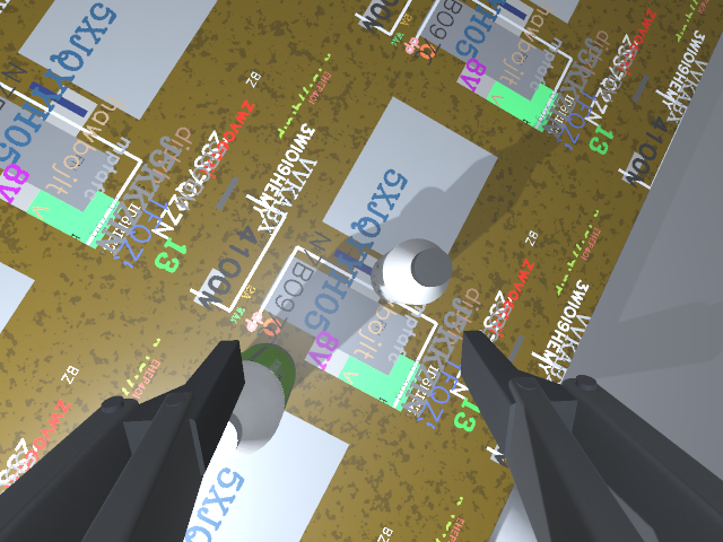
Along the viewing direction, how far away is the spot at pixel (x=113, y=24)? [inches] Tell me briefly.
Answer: About 16.7 in.
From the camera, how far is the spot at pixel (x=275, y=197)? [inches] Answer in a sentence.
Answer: The spot at pixel (x=275, y=197) sits about 16.9 in away.
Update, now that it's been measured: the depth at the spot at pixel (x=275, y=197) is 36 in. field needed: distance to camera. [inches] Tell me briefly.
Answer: According to the information above, 36 in.
